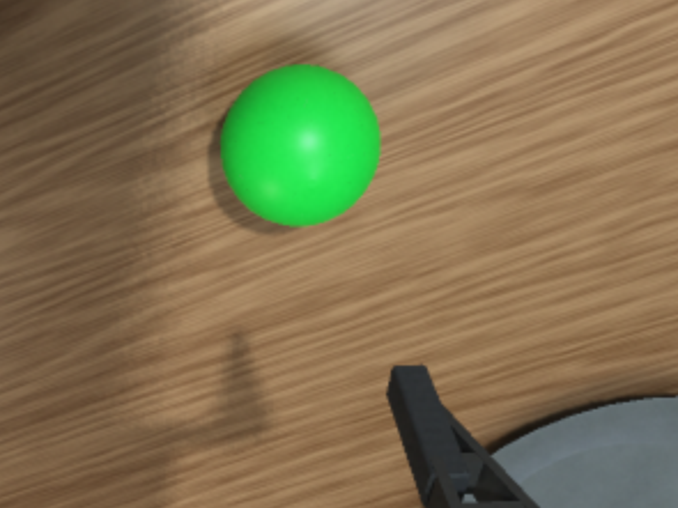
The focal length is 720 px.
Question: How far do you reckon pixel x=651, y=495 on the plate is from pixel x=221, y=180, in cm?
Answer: 32.8 cm

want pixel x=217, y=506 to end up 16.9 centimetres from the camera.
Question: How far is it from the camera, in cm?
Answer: 40.7 cm

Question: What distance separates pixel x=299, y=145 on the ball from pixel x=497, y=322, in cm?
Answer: 17.2 cm

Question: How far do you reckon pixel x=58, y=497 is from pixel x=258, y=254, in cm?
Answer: 19.3 cm

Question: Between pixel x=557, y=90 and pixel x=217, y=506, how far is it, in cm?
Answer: 27.8 cm

